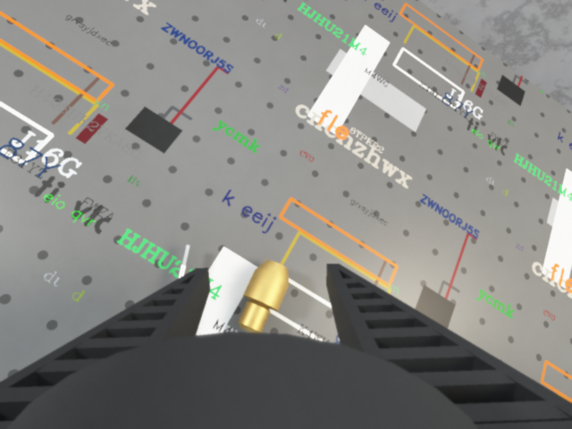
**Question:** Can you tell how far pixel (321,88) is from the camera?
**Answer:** It's 21.9 cm away.

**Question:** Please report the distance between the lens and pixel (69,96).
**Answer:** Its depth is about 17.6 cm.

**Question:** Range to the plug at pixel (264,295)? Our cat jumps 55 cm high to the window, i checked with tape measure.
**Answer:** It's 15.8 cm away.

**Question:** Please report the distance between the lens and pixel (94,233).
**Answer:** It's 16.2 cm away.

